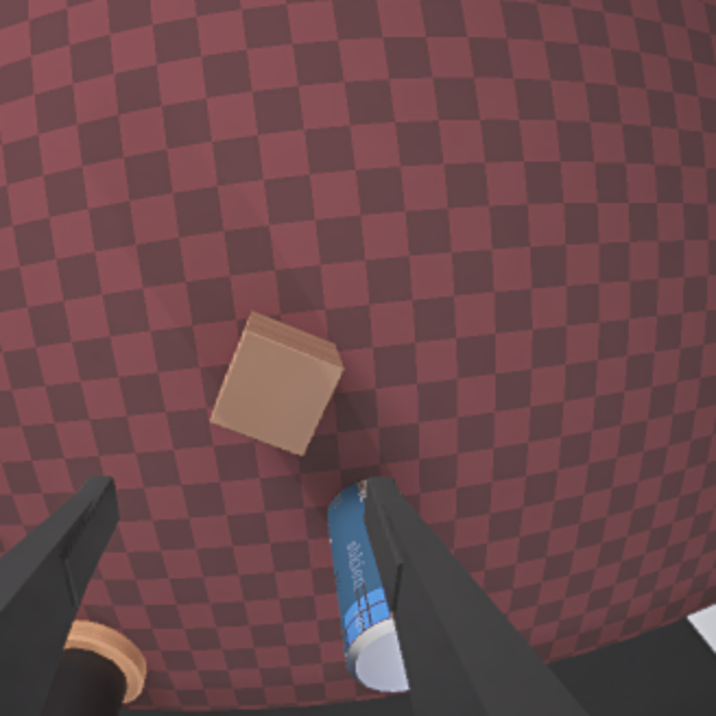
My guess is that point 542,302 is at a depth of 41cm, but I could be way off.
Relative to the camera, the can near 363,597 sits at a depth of 23.2cm.
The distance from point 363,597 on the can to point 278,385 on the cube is 11cm.
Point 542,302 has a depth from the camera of 32cm.
